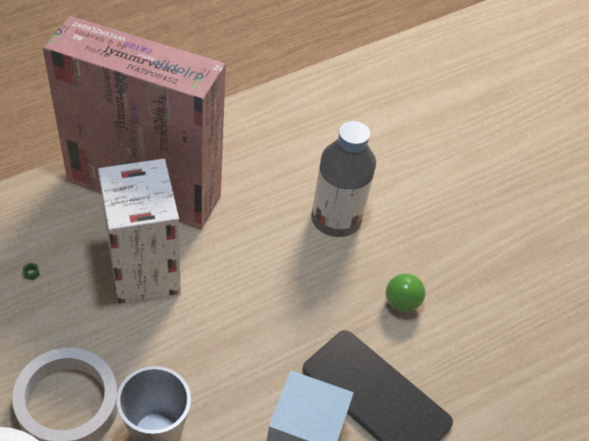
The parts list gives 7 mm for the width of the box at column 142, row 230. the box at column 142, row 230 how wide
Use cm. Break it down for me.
7 mm can't be right, so I'll go by the picture.
Distance from the camera ≈ 81.5 cm
Edges: (108, 236), (178, 225)
Span in pixels = √((178 - 108)² + (236 - 225)²) = 71 px
Focal length ≈ 870 px
True span = distance from the camera · span in pixels / focal length = 81.5 · 71 / 870 = 6.7 cm
